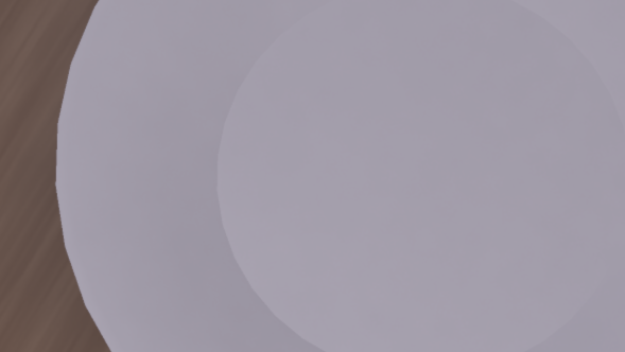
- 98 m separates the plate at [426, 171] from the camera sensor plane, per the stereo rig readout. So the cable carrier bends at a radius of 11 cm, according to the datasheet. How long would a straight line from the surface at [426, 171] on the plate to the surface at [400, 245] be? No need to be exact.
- roughly 2 cm
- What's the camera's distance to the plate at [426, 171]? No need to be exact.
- It looks closer to 98 cm, so I'd double-check that 98 m.
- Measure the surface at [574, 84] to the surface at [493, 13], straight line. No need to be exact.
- roughly 3 cm
